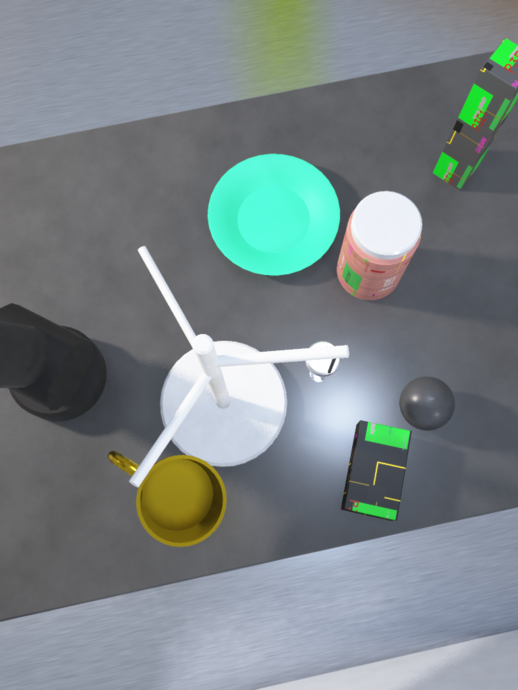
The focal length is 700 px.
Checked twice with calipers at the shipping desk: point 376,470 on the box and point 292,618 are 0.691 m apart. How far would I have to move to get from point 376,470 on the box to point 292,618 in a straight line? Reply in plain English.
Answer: 0.691 m
